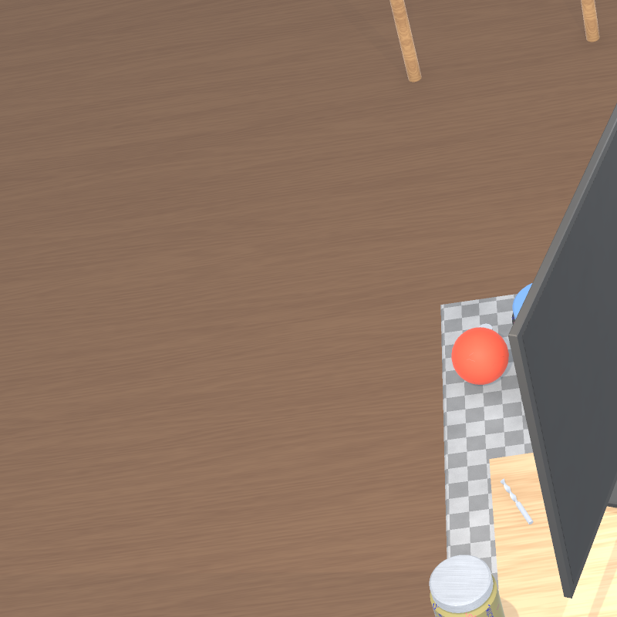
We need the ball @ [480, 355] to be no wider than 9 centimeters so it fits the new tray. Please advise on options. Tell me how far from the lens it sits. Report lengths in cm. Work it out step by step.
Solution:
Actual size ≈ 6.5 cm
Edges: (460, 376), (500, 336)
Apparent size = √((500 - 460)² + (376 - 336)²) = 57 px
Focal length ≈ 1680 px
Depth = focal length · actual size / apparent size = 1680 · 6.5 / 57 = 191.6 cm
